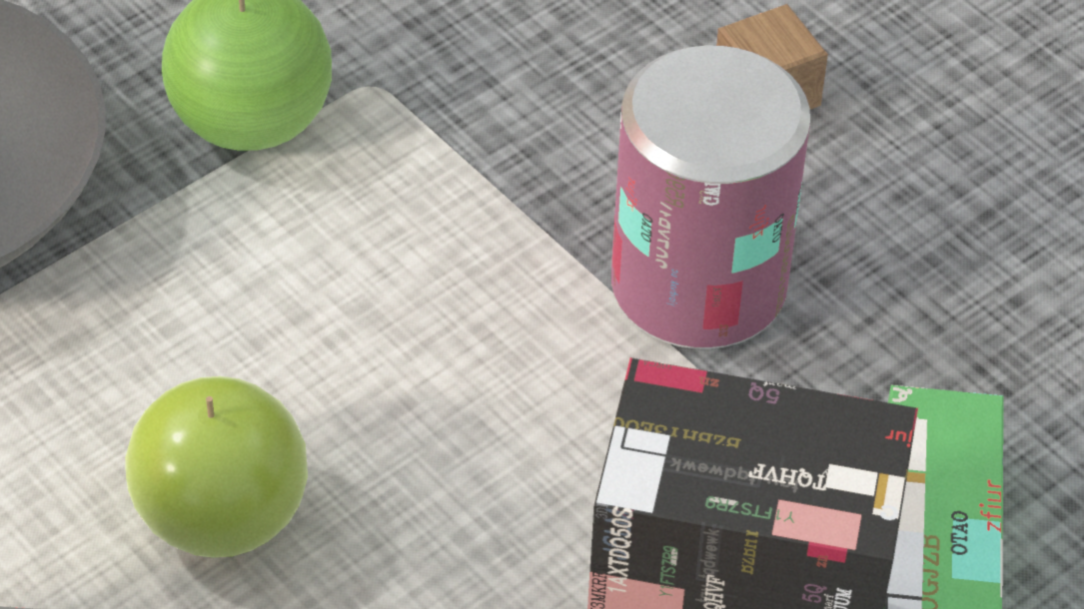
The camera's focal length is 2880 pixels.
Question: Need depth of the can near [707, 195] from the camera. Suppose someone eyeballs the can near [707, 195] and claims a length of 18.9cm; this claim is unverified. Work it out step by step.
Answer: Real size ≈ 12.5 cm
Edge pixels: (701, 347), (720, 46)
Size in the image = sqrt((720 - 701)^2 + (347 - 46)^2) = 302 px
Distance from the camera = focal length * real size / size in the image = 2880 * 12.5 / 302 = 119.2 cm
